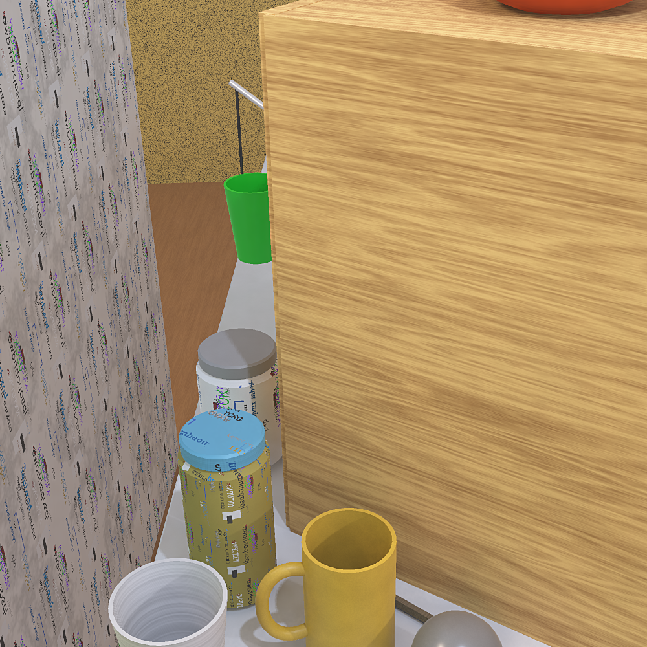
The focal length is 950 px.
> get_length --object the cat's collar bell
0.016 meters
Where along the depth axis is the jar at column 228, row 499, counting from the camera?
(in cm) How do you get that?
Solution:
Real size ≈ 6.8 cm
Edges: (184, 513), (272, 502)
Size in pixels = √((272 - 184)² + (513 - 502)²) = 89 px
Depth = focal length · real size / size in pixels = 950 · 6.8 / 89 = 72.6 cm
